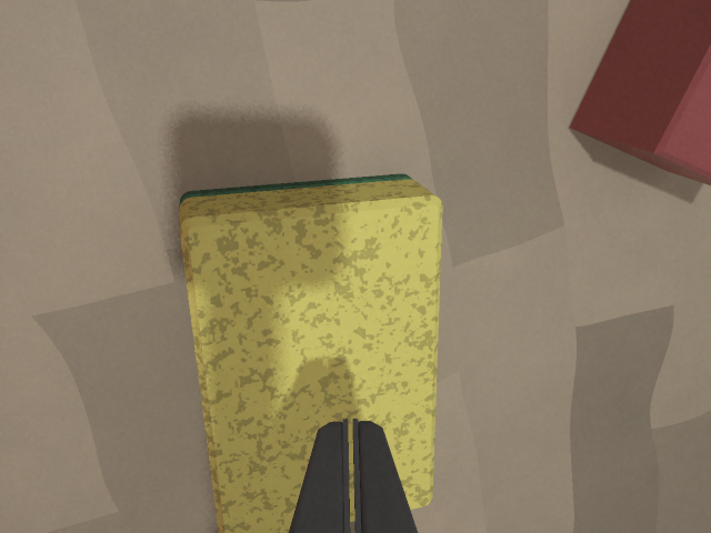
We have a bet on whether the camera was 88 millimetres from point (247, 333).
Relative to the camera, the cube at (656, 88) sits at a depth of 175 millimetres.
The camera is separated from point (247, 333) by 174 millimetres.
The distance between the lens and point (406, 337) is 187 millimetres.
